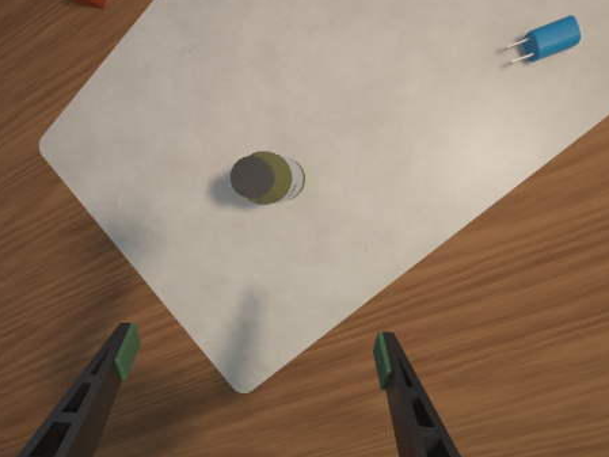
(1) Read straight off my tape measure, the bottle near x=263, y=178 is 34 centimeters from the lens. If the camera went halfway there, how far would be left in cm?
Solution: 17 centimetres
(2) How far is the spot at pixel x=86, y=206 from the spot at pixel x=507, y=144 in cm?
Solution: 54.9 centimetres
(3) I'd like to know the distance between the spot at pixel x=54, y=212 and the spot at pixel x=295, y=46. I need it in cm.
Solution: 41.6 centimetres
